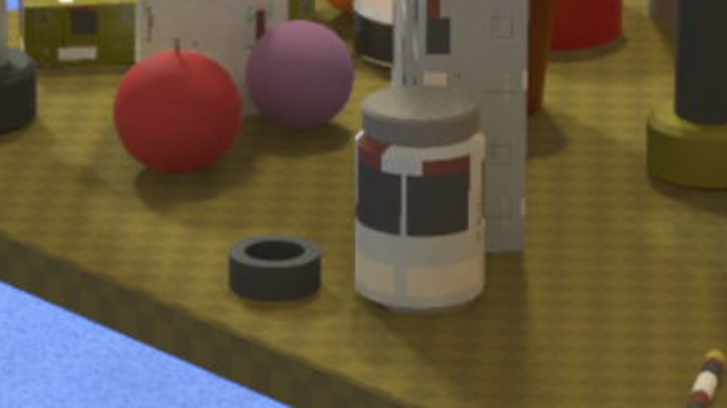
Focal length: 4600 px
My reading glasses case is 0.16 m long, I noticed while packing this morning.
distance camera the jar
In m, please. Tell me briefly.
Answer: The camera is separated from the jar by 2.31 m.
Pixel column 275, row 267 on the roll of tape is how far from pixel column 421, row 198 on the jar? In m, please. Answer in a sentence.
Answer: Between pixel column 421, row 198 on the jar and pixel column 275, row 267 on the roll of tape, the distance is 0.09 m.
